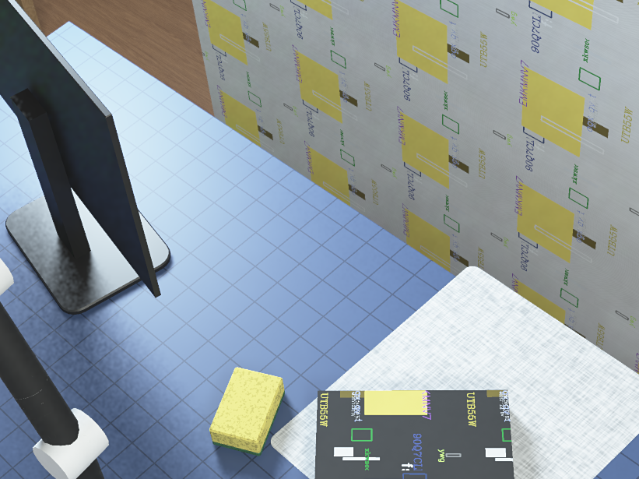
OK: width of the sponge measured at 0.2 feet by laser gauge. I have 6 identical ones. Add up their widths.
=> 1.2 feet
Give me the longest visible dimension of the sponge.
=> 0.3 feet
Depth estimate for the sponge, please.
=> 4.8 feet
